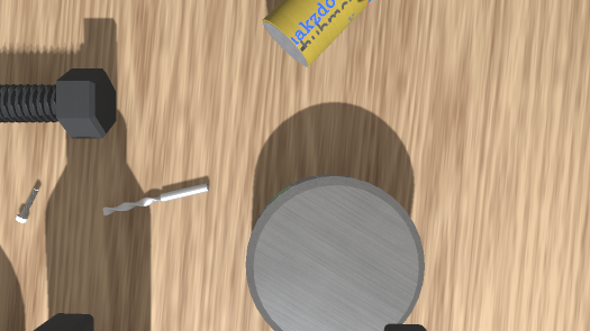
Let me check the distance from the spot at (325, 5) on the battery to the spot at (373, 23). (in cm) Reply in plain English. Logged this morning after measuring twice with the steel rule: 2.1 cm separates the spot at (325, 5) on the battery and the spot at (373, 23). No need to estimate: it's 2.1 centimetres.
